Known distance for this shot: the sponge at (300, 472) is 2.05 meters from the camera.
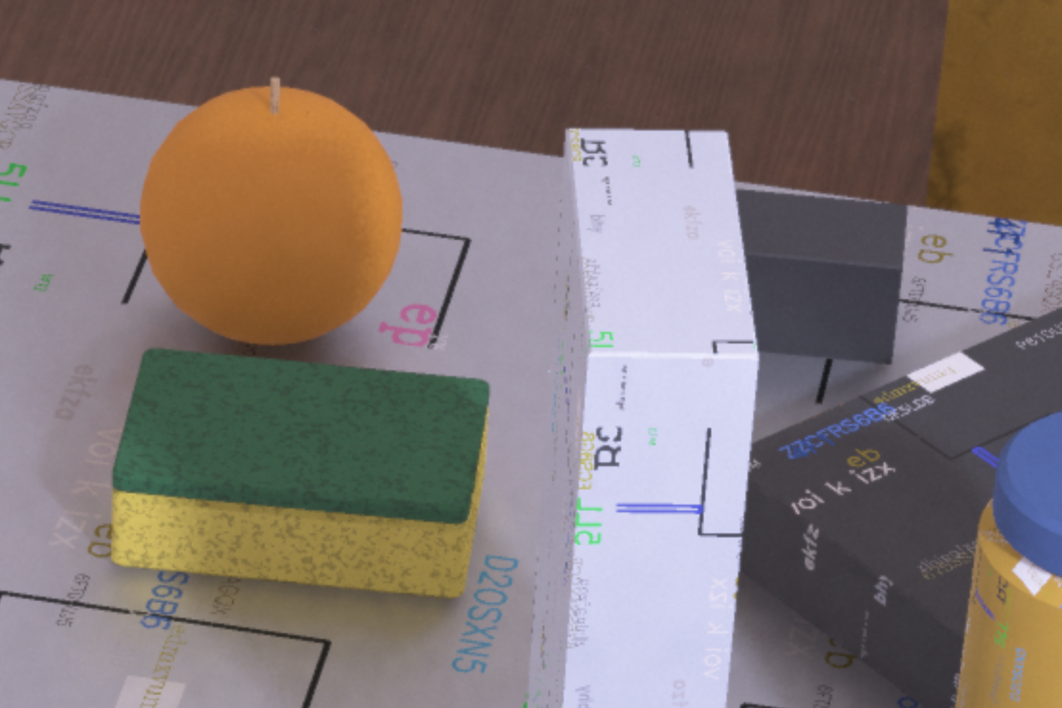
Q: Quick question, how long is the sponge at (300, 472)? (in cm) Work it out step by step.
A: Depth = 205.0 cm, as given
Endpoints: (118, 454), (481, 490)
Size in pixels = √((481 - 118)² + (490 - 454)²) = 365 px
Focal length ≈ 5570 px
True size = depth × size in pixels / focal length = 205.0 × 365 / 5570 = 13.4 cm
